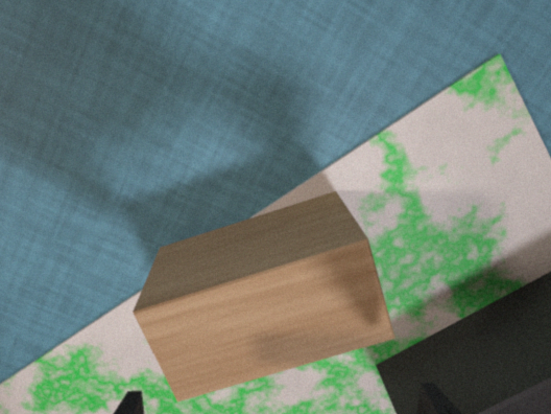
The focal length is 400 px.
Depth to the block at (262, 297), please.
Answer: Depth: 14.9 cm.
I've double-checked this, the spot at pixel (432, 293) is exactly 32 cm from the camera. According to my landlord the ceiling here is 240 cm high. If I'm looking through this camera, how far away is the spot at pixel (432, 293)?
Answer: 32 cm.
